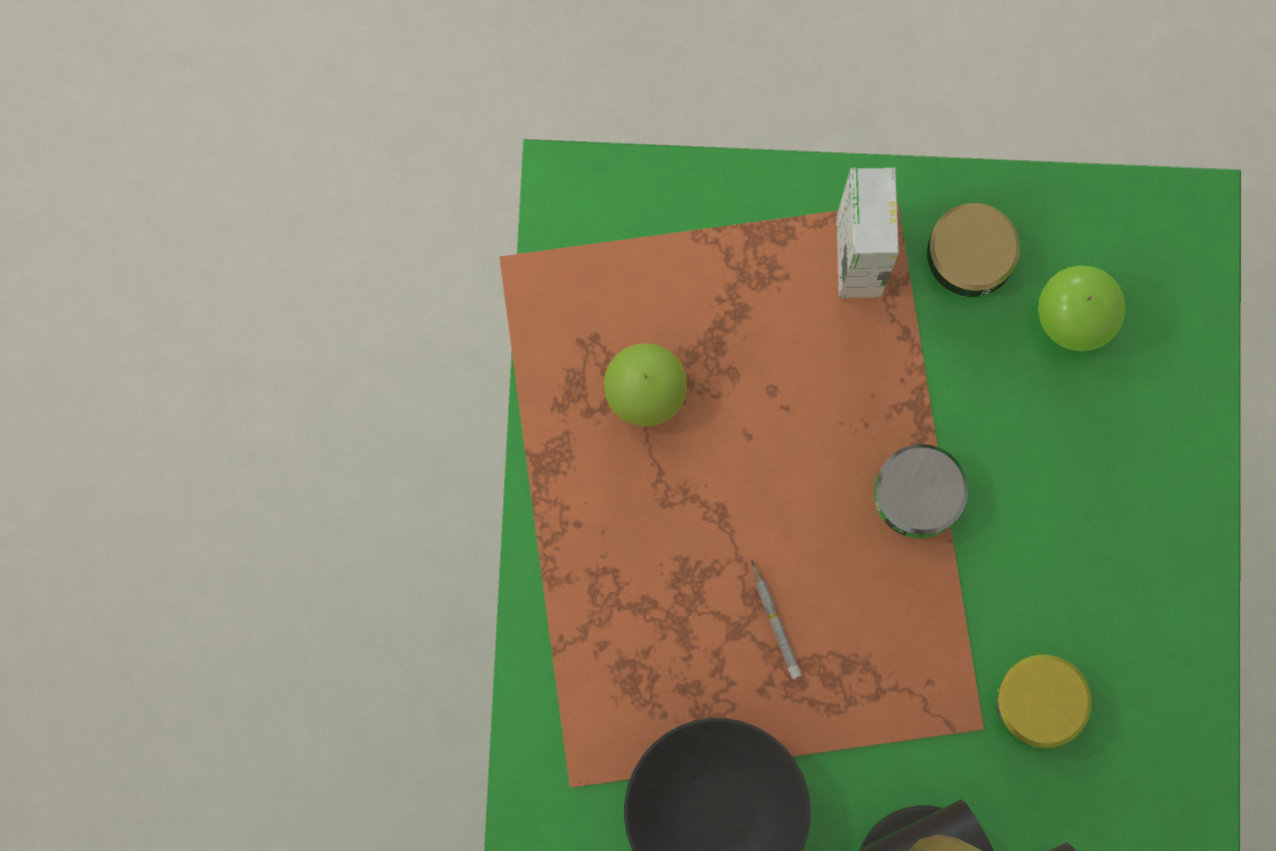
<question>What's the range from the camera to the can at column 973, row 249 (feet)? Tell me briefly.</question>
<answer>Looks like 7.8 feet.</answer>
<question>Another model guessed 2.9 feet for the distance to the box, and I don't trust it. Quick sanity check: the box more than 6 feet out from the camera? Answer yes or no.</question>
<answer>yes</answer>
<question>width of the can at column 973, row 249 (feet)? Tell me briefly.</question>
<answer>Looks like 0.3 feet.</answer>
